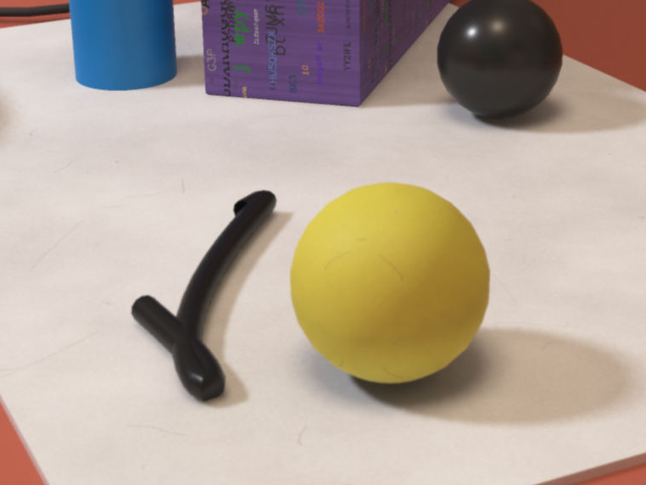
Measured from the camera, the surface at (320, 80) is 49cm away.
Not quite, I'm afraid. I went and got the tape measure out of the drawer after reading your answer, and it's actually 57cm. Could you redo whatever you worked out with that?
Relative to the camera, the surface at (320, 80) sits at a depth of 57cm.
